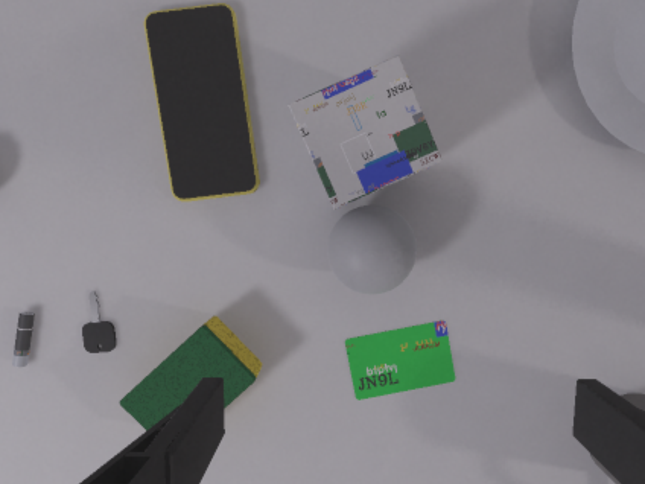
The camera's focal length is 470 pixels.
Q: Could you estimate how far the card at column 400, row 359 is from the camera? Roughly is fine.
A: 39 cm
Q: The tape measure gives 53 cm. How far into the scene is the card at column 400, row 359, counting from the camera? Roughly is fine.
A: 53 cm
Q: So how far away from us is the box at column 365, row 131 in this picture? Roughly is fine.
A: 39 cm
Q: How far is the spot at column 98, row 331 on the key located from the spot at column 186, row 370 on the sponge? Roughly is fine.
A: 13 cm
